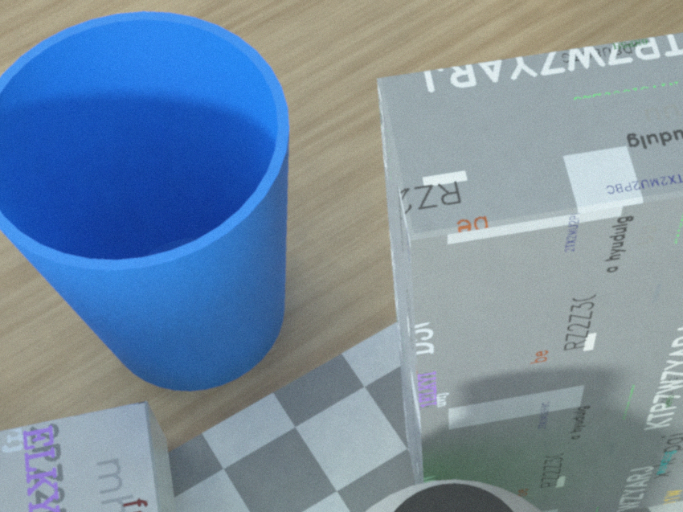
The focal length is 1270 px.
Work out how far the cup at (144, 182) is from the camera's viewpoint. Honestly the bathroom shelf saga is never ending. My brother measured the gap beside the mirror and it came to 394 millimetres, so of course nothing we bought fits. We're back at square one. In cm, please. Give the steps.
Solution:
Physical size ≈ 10.8 cm
Edge pixels: (39, 43), (284, 310)
Size in pixels = √((284 - 39)² + (310 - 43)²) = 362 px
Distance = focal length × physical size / size in pixels = 1270 × 10.8 / 362 = 37.9 cm
